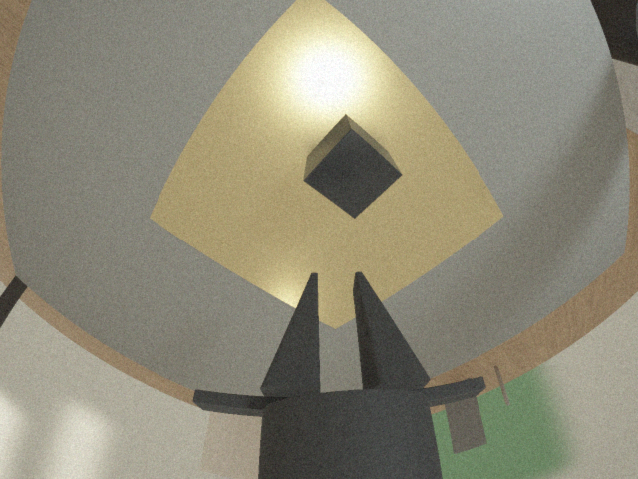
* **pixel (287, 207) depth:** 9 inches
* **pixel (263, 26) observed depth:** 6 inches
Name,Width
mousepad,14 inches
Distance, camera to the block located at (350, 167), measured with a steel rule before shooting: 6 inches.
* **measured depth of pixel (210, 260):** 10 inches
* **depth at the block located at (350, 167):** 6 inches
